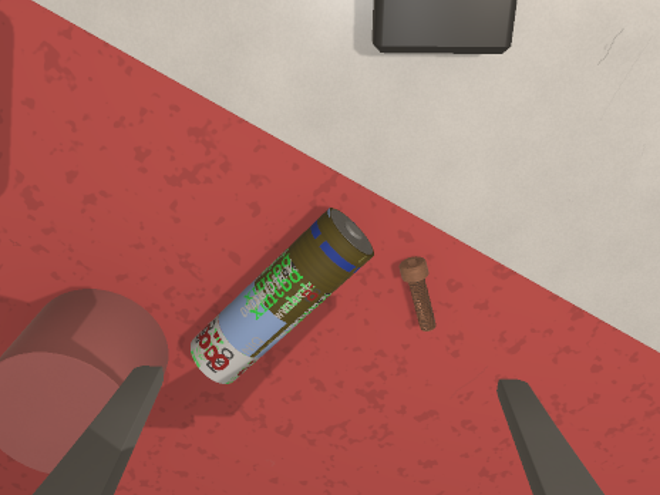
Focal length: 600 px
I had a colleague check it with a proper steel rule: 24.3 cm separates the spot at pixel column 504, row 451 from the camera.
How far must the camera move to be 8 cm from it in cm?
16.3

